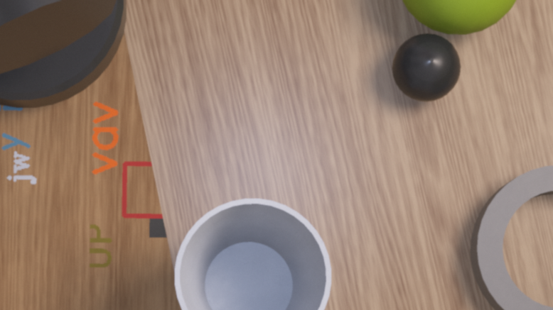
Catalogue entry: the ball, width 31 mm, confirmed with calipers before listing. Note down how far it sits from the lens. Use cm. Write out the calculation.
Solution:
Actual span ≈ 3.1 cm (given)
Endpoints: (402, 91), (450, 43)
Span in pixels = √((450 - 402)² + (91 - 43)²) = 68 px
Focal length ≈ 1350 px
Depth = focal length · actual span / span in pixels = 1350 · 3.1 / 68 = 61.5 cm
